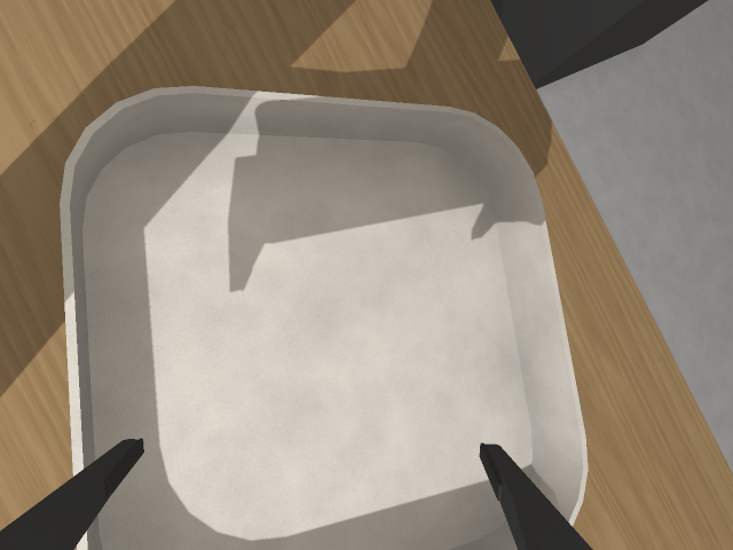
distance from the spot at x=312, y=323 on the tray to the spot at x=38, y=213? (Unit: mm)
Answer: 131
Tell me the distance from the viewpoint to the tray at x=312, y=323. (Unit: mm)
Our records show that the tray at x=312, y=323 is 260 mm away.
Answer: 260
